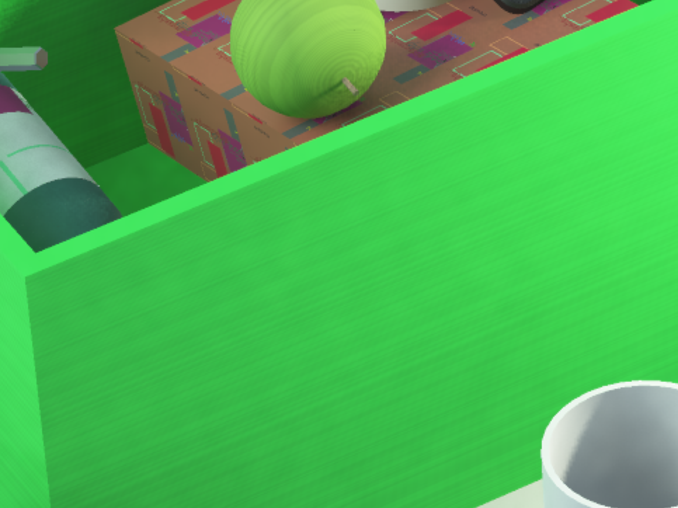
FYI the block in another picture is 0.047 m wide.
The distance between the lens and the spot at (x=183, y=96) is 2.84 m.
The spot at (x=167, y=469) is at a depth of 2.67 m.
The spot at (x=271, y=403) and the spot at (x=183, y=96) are 0.21 m apart.
